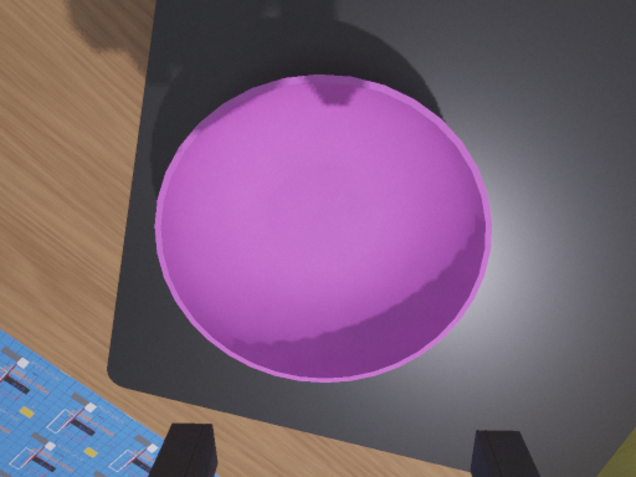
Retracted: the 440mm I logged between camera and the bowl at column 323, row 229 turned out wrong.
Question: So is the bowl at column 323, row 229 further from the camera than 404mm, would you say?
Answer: Nope

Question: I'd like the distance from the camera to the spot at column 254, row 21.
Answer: Approximately 230mm

